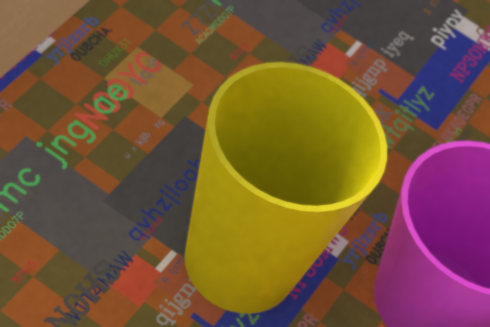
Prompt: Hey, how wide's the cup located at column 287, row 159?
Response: roughly 76 millimetres

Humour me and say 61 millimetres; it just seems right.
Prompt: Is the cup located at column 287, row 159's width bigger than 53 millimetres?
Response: yep

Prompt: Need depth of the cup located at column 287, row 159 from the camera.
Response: roughly 635 millimetres

